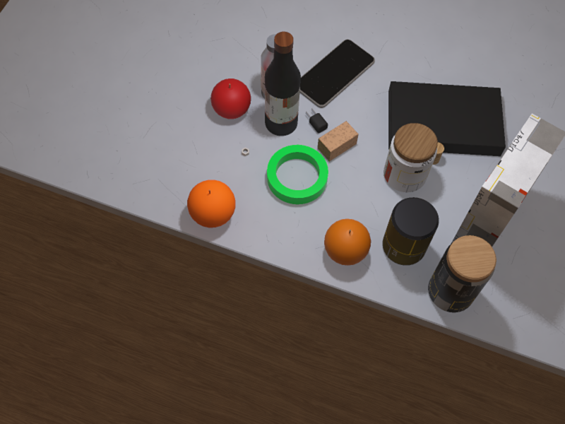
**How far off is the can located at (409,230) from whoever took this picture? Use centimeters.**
112.9 cm

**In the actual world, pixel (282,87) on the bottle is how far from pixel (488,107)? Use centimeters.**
39.2 cm

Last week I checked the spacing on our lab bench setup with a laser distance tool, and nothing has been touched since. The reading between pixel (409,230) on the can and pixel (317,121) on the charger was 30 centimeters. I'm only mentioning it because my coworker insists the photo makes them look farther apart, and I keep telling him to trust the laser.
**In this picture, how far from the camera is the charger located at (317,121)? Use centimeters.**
131 cm

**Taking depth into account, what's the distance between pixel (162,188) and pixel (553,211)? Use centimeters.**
67.2 cm

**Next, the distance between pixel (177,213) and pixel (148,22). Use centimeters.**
42.4 cm

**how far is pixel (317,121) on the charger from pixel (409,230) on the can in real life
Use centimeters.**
30 cm

